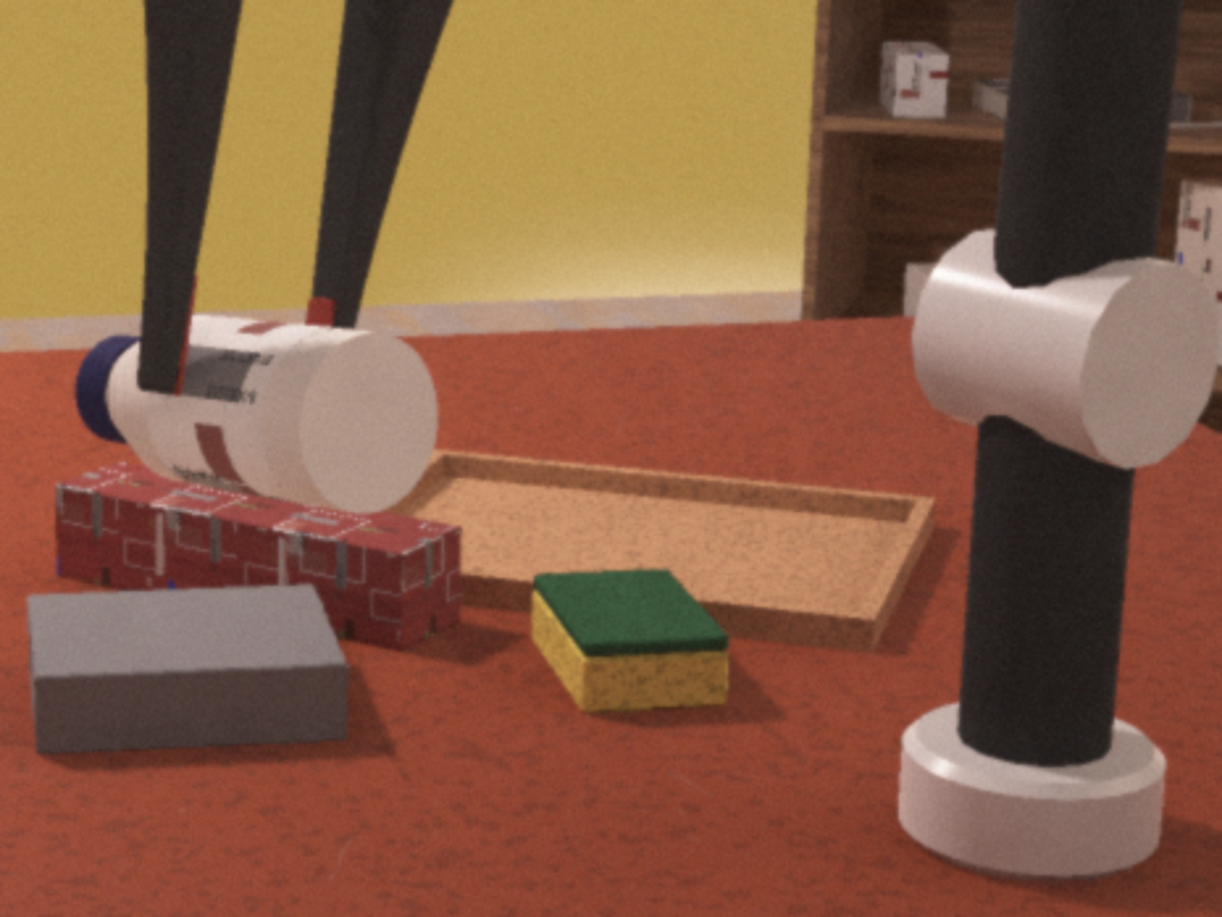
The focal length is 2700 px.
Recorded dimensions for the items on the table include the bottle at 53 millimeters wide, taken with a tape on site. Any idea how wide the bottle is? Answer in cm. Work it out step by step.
Physical size ≈ 5.3 cm (your figure)
No estimate is needed, so the answer is 5.3 cm.
